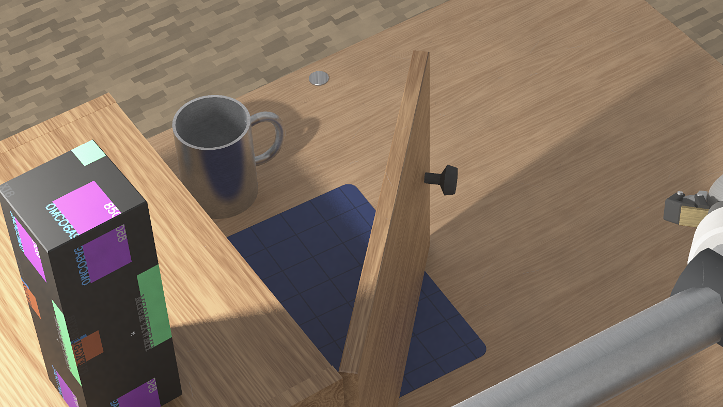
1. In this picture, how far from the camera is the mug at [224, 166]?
63.2 inches
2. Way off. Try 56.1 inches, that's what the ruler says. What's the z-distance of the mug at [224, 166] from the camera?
56.1 inches
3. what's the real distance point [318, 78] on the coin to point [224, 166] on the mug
7.8 inches
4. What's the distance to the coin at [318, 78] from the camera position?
62.4 inches
